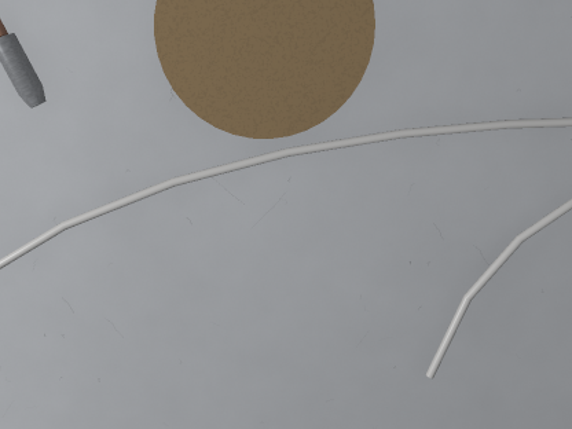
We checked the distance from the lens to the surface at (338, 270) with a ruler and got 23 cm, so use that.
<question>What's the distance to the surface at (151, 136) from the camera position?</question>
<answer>about 21.1 cm</answer>
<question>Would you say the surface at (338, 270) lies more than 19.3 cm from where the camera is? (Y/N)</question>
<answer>Y</answer>
